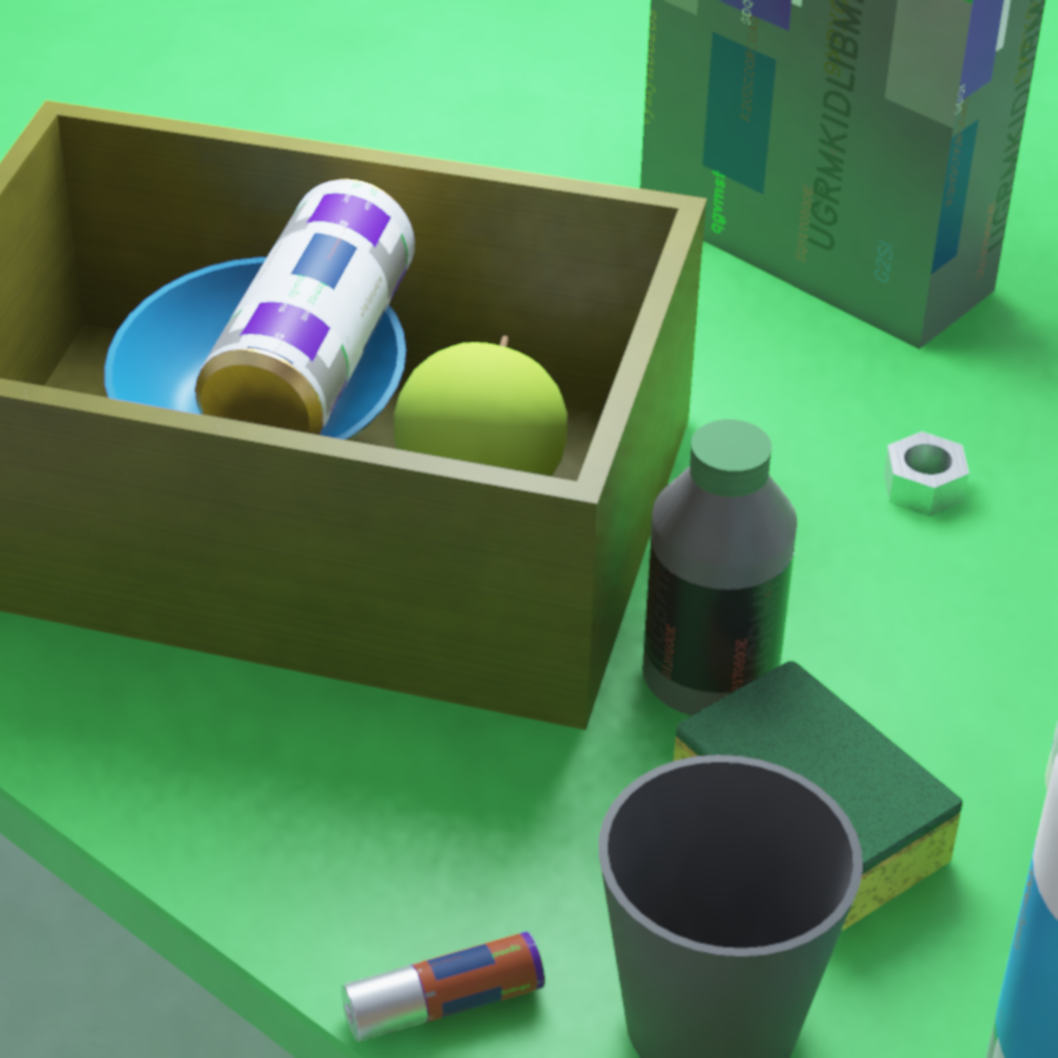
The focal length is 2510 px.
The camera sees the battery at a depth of 88 centimetres.
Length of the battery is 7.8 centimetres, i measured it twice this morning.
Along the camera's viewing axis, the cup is 95.7 centimetres out.
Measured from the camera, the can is 106.4 centimetres away.
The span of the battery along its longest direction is 7.8 centimetres.
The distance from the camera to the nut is 118.4 centimetres.
